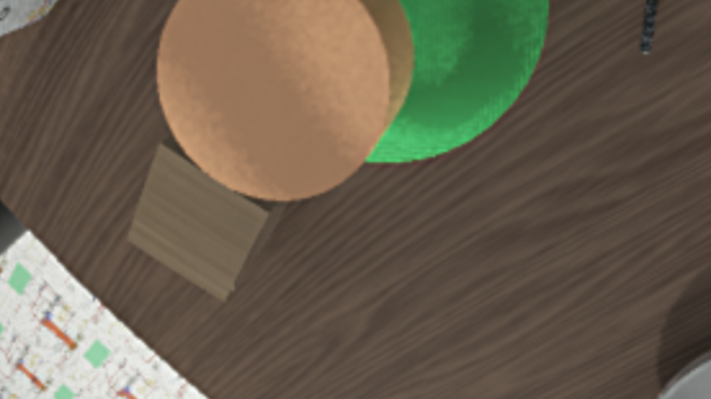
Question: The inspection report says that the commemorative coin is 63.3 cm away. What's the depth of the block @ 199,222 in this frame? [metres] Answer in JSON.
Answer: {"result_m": 0.239}

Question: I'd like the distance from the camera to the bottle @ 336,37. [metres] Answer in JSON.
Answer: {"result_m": 0.068}

